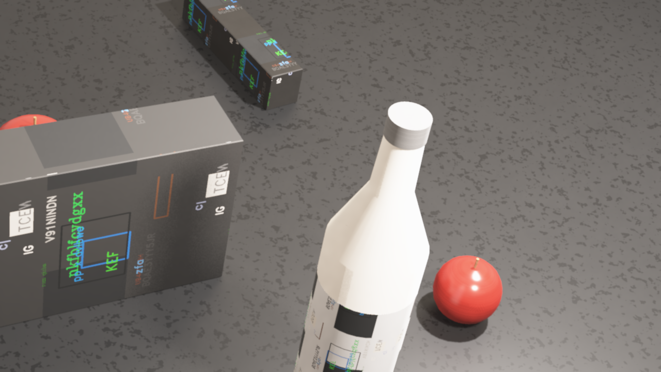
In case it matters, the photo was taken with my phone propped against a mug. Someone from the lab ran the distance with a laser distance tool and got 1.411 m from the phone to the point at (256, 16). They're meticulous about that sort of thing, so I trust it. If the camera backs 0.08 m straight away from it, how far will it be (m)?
1.491

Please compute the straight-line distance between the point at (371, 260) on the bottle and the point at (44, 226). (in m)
0.261

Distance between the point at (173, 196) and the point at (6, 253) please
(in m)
0.133

